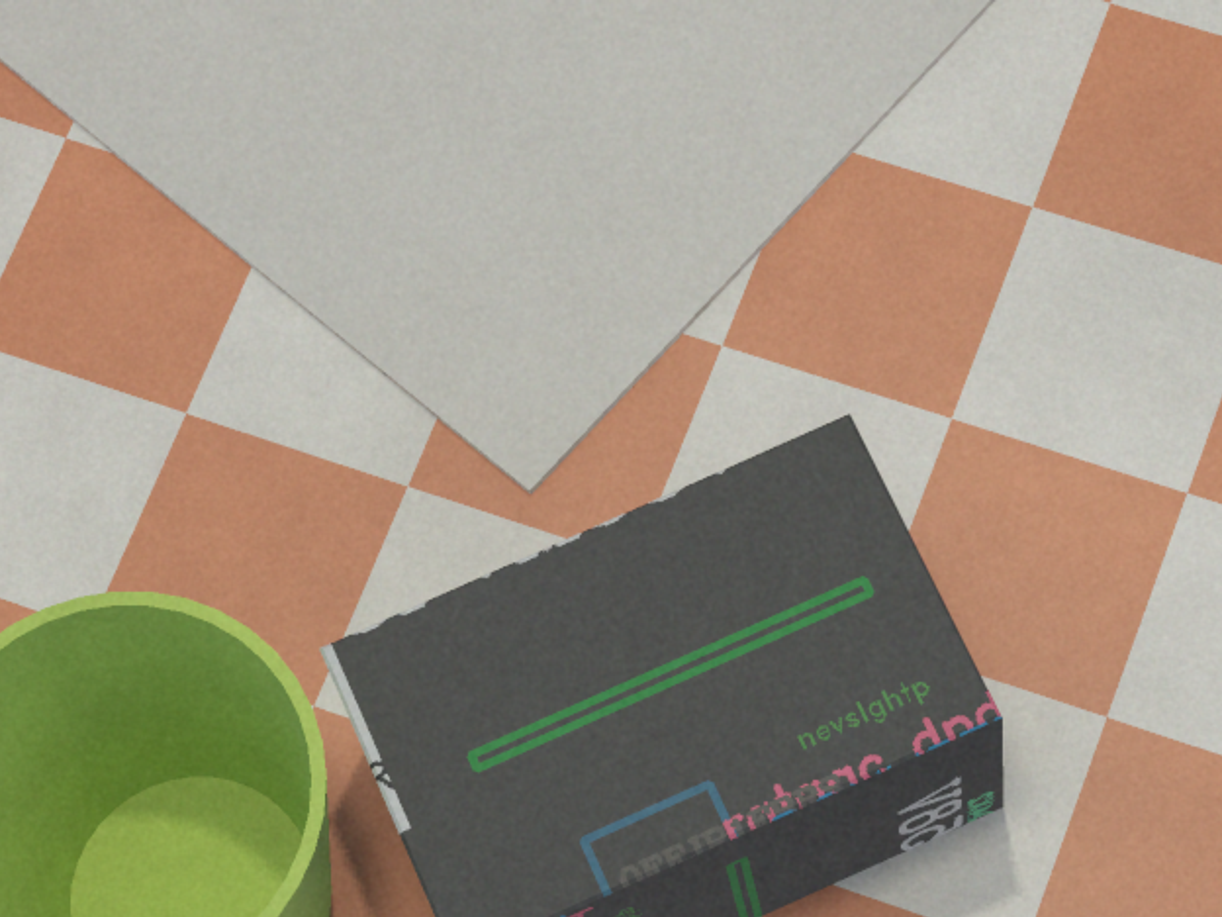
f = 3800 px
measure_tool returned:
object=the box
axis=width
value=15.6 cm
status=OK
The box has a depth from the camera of 100.2 cm.
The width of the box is 15.6 cm.
